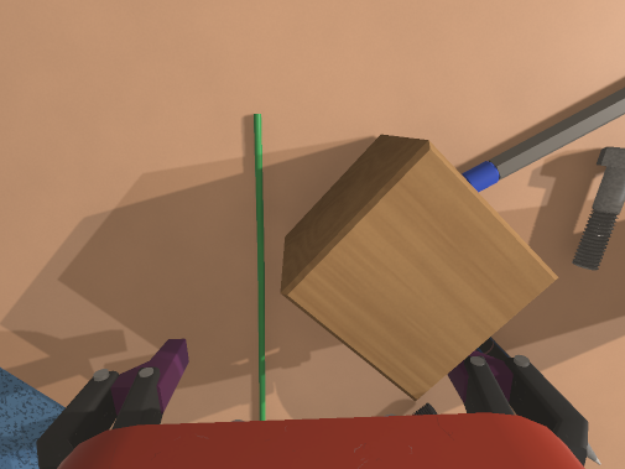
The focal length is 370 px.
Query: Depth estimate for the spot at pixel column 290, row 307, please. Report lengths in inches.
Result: 6.6 in
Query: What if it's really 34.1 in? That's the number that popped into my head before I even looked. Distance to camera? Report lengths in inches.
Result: 6.6 in
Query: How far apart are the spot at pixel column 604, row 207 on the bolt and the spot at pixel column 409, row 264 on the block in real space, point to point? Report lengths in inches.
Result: 4.1 in
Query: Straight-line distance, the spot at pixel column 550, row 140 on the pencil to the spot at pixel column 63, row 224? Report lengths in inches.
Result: 7.8 in
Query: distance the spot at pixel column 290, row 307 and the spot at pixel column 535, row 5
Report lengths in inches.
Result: 6 in
